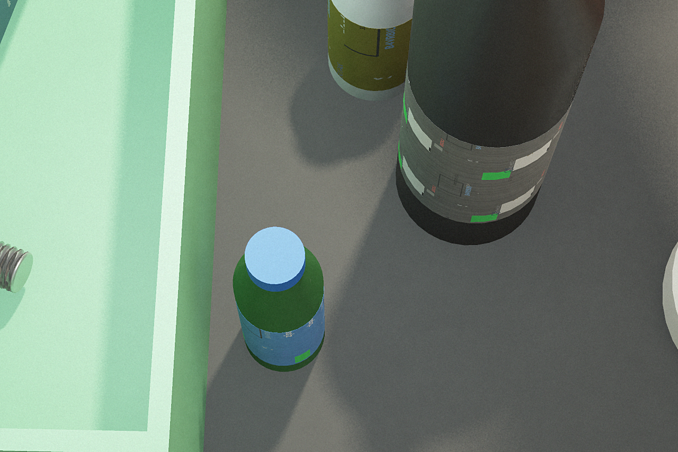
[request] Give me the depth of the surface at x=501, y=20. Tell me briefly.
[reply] Depth: 0.645 meters.
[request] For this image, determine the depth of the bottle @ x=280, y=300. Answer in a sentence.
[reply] The camera is 0.747 meters from the bottle @ x=280, y=300.
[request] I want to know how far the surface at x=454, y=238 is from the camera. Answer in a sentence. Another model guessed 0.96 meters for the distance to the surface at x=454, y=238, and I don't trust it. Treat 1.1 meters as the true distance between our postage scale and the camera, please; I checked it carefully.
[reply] The depth is 0.877 meters.
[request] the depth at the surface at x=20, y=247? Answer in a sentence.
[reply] The camera is 0.882 meters from the surface at x=20, y=247.
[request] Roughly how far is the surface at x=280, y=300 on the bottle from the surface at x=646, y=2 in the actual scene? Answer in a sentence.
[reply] The distance is about 0.348 meters.
